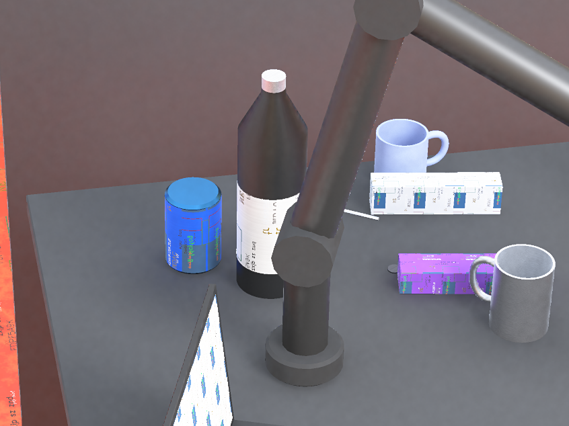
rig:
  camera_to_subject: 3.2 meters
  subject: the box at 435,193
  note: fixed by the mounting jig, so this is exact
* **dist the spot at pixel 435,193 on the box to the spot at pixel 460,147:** 0.52 meters.
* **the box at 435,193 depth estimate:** 3.2 meters.
